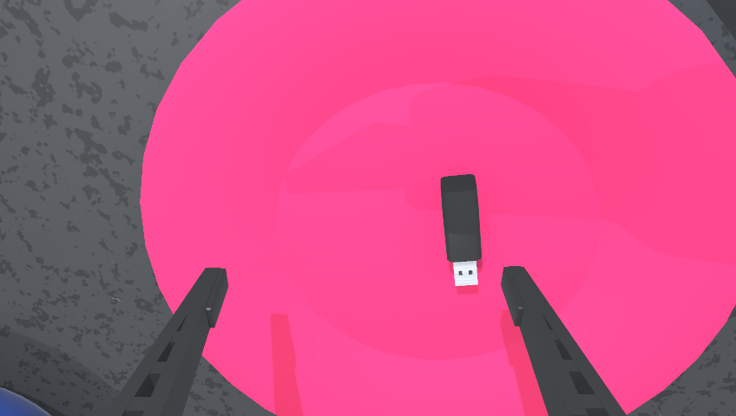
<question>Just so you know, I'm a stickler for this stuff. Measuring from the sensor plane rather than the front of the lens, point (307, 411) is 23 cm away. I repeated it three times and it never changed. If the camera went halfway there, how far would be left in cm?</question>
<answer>That would be 11.5 cm.</answer>
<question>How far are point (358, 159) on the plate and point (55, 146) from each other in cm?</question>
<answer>I get 11.2 cm.</answer>
